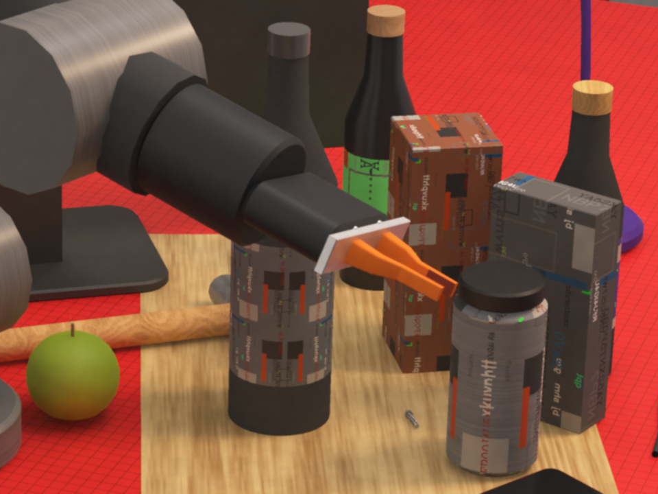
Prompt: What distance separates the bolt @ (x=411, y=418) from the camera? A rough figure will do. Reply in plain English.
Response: Close to 210 centimeters.

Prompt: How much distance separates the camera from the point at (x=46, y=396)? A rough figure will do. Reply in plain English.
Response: Close to 206 centimeters.

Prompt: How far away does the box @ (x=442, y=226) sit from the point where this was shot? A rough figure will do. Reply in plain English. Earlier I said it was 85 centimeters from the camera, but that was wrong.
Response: 214 centimeters.

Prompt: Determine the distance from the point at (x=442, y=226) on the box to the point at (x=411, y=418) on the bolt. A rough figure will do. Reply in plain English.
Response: My estimate is 15 centimeters.

